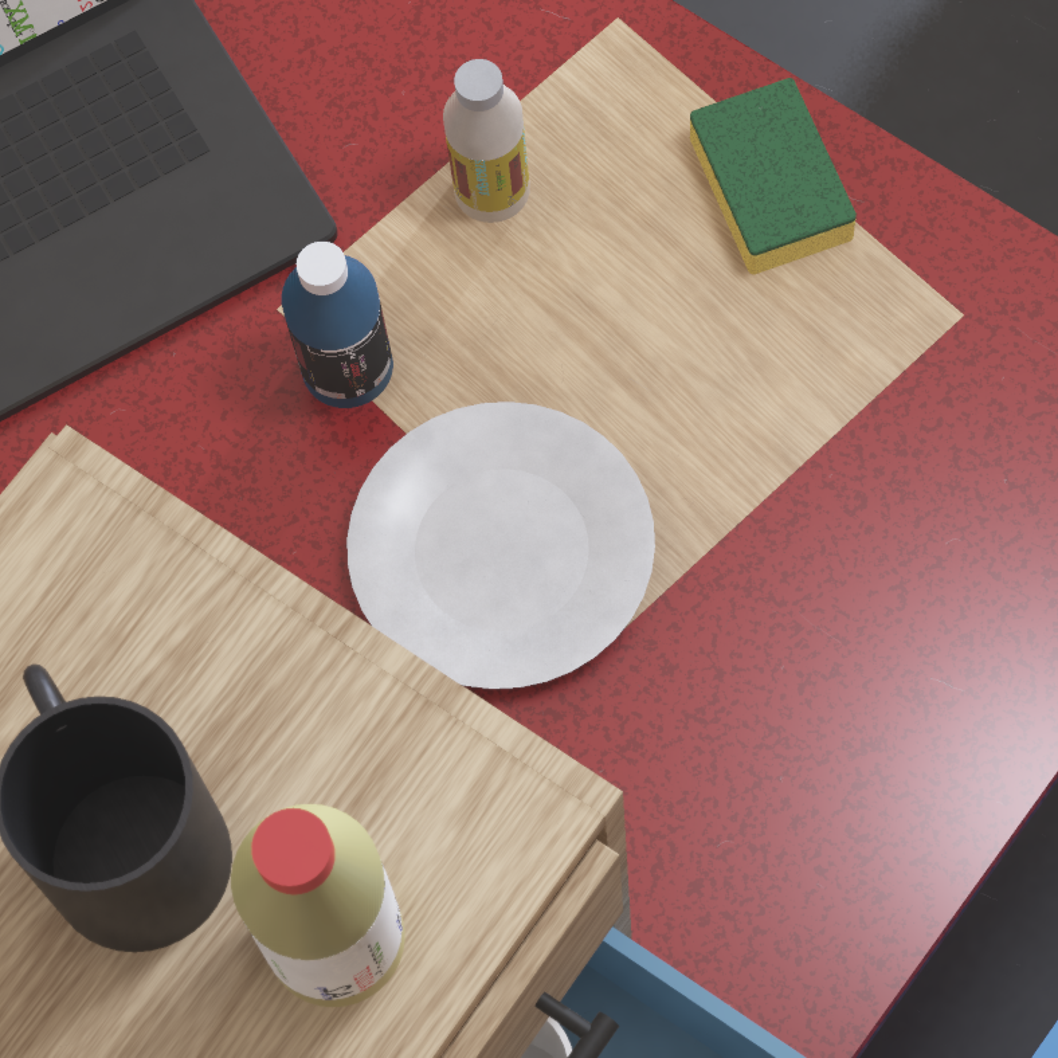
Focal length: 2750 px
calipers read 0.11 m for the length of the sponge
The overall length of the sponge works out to 0.11 m.
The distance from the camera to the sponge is 1.65 m.
